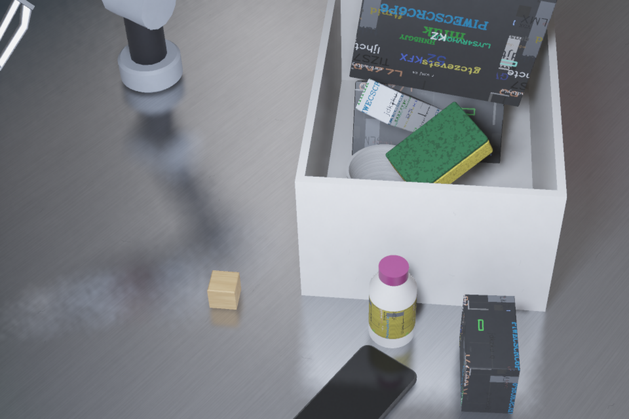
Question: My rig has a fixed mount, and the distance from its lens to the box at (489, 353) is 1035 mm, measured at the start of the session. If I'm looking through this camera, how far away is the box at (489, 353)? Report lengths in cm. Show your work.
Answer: Depth ~ 103.5 cm (from the question)
So the depth is 103.5 cm.
